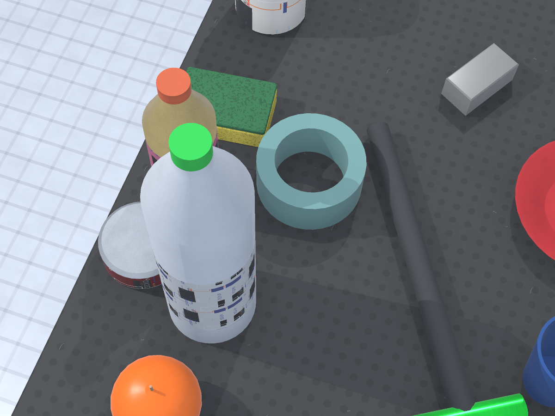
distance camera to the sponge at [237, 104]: 95.5 centimetres.
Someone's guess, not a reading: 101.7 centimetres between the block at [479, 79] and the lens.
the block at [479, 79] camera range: 97.7 centimetres.
